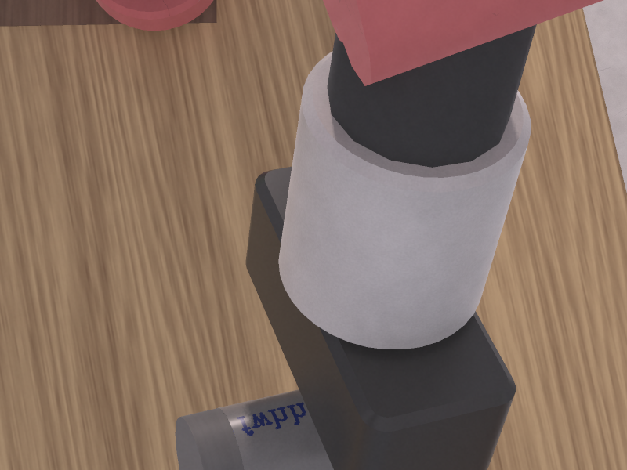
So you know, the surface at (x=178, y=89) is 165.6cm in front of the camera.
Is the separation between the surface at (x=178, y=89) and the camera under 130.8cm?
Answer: No.
